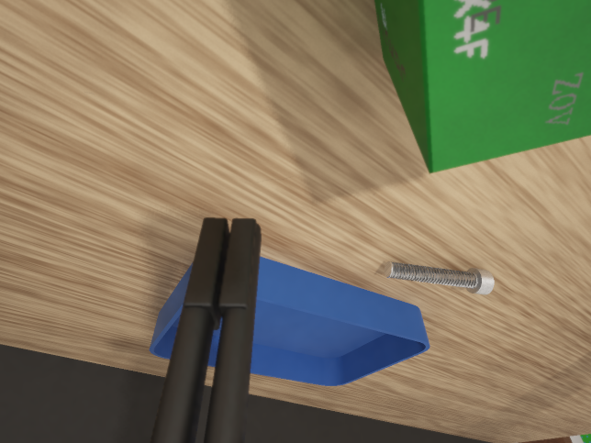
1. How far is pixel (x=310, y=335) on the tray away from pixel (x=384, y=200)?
20cm
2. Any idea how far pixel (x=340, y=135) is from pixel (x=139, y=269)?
18cm
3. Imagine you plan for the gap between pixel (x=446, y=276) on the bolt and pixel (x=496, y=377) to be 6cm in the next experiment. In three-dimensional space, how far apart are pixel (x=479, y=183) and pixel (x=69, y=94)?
21cm
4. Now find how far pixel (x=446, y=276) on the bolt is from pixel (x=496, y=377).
33cm
